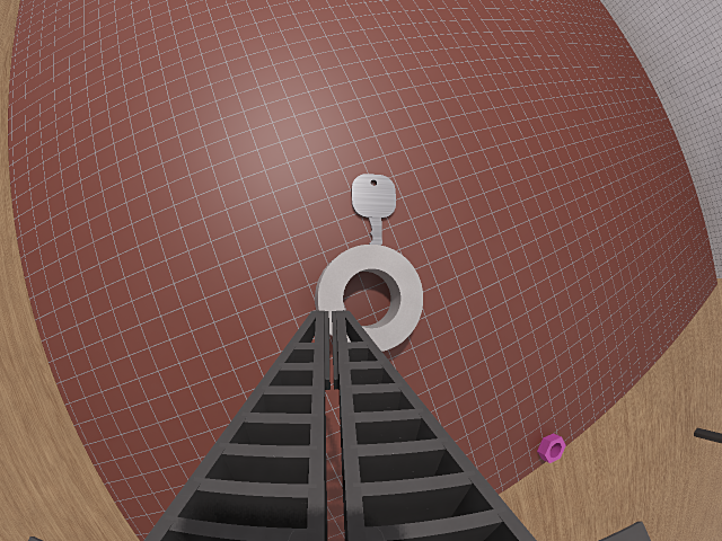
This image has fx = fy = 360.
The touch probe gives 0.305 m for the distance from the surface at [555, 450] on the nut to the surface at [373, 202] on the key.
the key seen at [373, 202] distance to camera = 0.279 m
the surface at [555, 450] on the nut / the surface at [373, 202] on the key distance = 0.305 m
